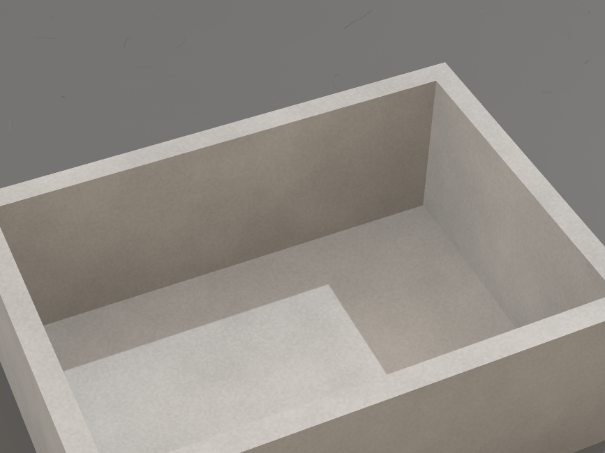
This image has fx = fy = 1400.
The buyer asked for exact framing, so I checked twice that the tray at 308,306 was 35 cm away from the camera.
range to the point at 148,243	34 cm
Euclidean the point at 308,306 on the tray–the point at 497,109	10 cm
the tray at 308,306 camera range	35 cm
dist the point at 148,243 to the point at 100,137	7 cm
